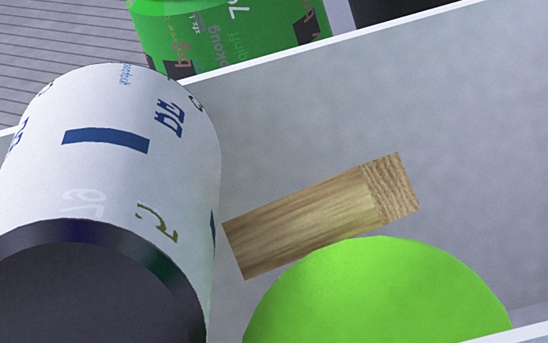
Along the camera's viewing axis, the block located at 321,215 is 0.438 m out.
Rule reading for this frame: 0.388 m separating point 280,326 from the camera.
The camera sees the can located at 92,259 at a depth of 0.359 m.
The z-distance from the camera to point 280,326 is 0.388 m.
